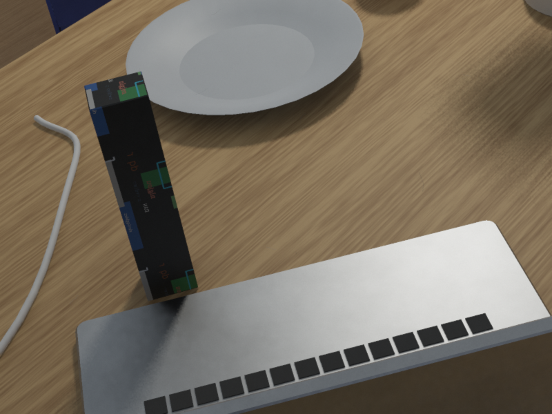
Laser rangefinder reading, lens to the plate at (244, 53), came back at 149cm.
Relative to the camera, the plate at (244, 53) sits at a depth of 149cm.
